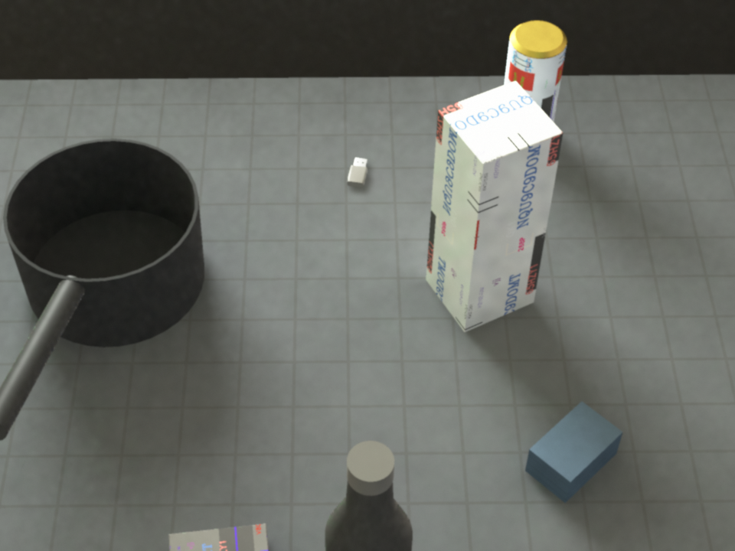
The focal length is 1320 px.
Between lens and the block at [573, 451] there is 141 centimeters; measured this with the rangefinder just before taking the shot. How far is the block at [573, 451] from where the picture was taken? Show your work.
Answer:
Distance from the camera ≈ 141.0 cm (given)
Answer: 141.0 cm
